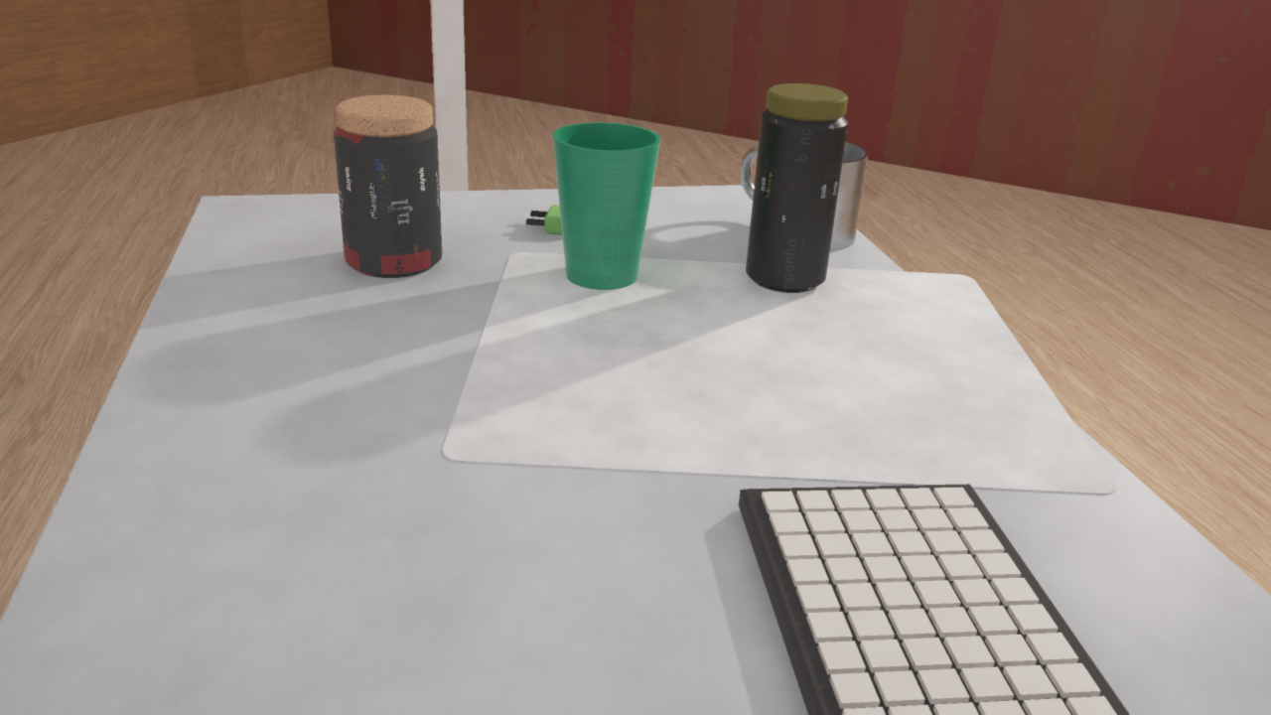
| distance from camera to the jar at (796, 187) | 78.7 cm |
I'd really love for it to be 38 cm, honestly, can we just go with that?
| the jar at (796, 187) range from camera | 78.7 cm |
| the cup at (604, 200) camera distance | 77.8 cm |
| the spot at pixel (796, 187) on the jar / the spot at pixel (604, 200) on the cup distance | 14.6 cm |
